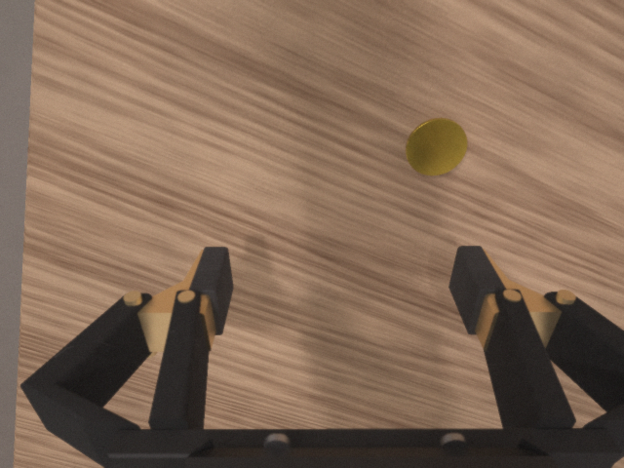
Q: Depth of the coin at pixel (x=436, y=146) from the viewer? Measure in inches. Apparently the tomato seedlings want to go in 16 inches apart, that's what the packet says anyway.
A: 6.5
